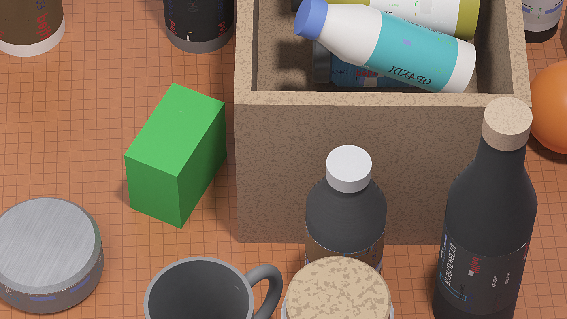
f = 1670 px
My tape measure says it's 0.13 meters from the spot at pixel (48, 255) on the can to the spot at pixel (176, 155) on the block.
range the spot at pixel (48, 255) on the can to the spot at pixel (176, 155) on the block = 0.13 meters
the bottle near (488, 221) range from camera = 1.205 meters
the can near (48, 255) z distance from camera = 1.338 meters
